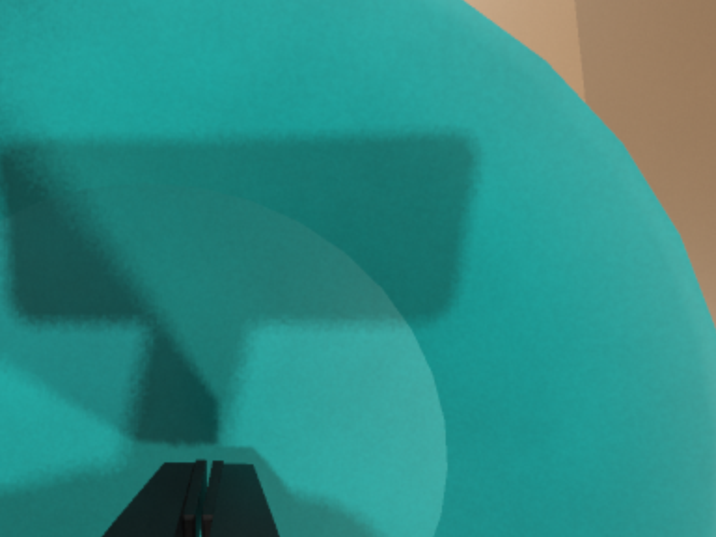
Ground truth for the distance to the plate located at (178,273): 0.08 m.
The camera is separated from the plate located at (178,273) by 0.08 m.
